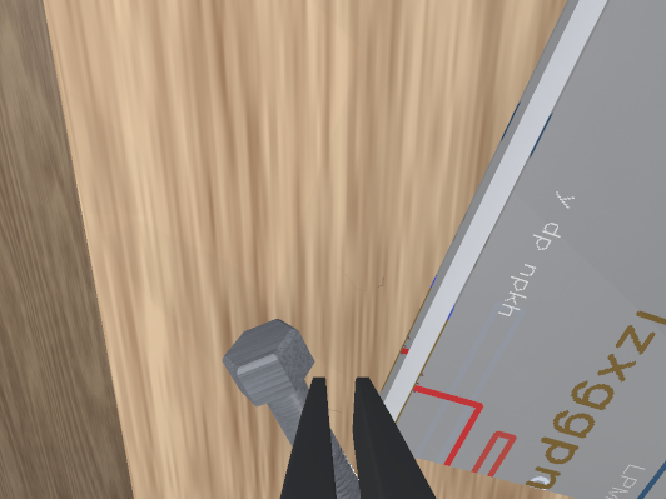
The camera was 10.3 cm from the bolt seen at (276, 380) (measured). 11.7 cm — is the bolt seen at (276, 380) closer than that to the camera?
Yes.

